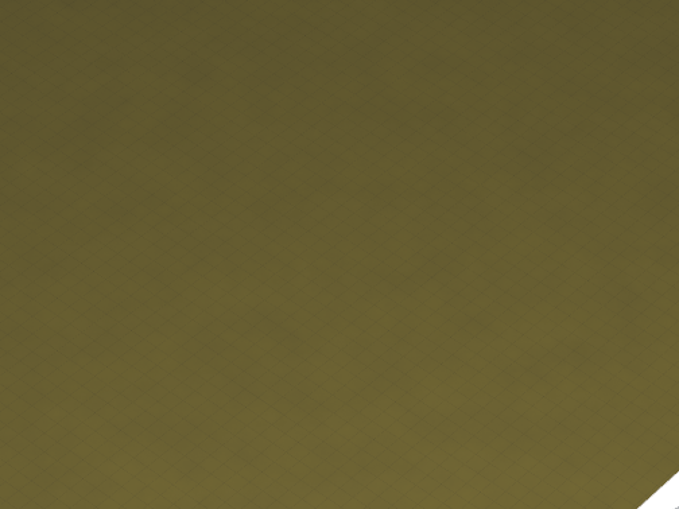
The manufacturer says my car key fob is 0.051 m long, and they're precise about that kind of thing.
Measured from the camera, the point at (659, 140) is 4 m away.
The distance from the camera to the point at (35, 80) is 4.1 m.
